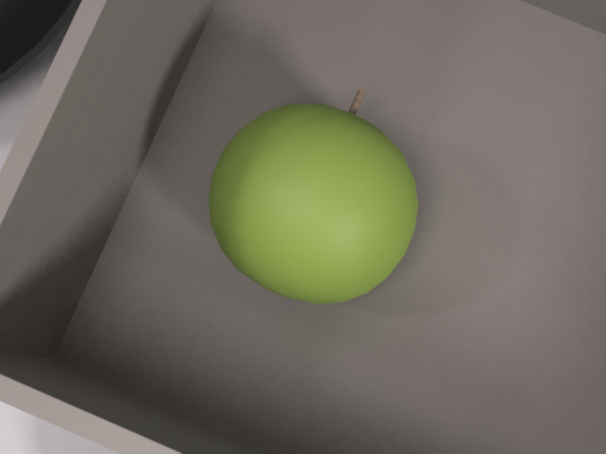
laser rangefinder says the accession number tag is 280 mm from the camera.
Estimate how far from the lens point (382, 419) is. 362 mm.
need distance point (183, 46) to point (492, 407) 167 mm.
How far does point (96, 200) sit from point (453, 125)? 133 mm.
